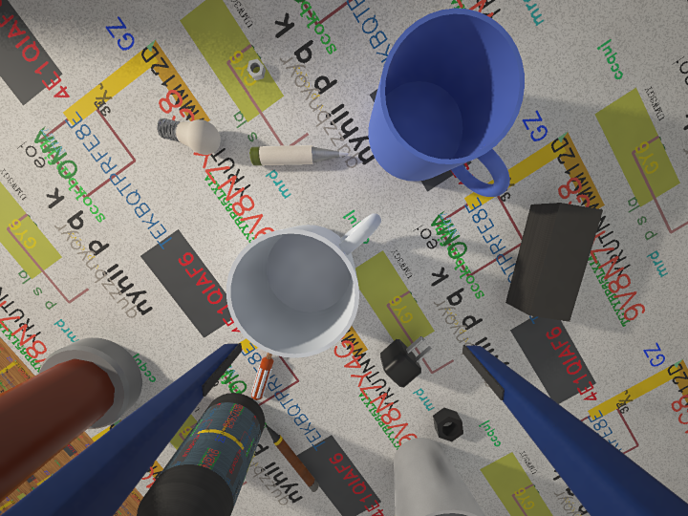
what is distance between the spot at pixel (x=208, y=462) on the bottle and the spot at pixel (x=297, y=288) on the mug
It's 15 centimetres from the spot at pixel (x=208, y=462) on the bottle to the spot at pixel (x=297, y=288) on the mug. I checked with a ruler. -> 15 centimetres
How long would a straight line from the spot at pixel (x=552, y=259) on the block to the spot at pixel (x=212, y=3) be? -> 35.8 centimetres
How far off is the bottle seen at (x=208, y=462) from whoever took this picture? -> 20.8 centimetres
